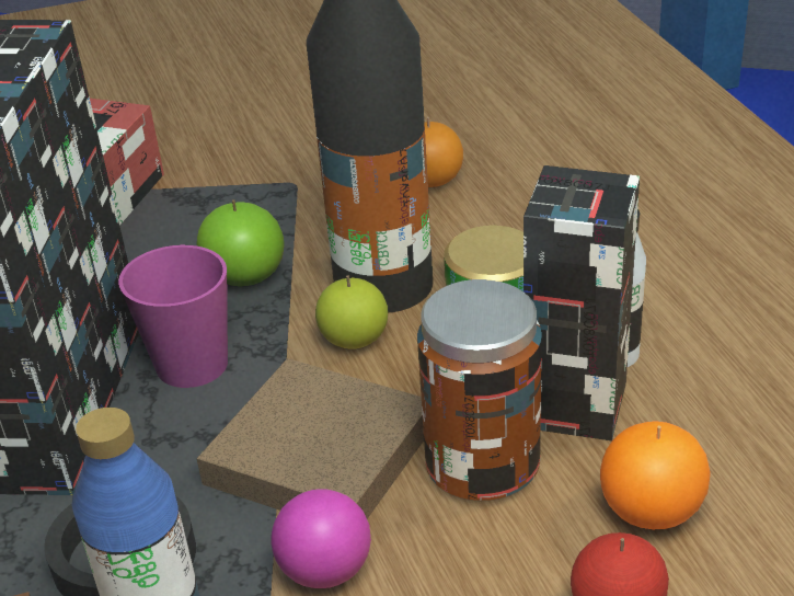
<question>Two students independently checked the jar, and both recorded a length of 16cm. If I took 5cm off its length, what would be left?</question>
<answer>11cm</answer>
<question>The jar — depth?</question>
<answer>88.3cm</answer>
